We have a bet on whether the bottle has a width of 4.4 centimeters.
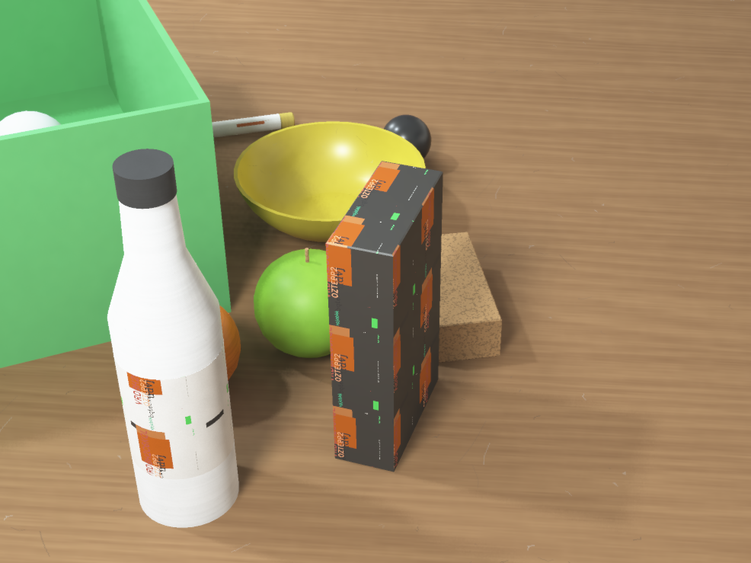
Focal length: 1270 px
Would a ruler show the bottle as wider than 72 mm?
no

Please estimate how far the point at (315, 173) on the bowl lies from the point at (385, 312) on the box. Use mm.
359

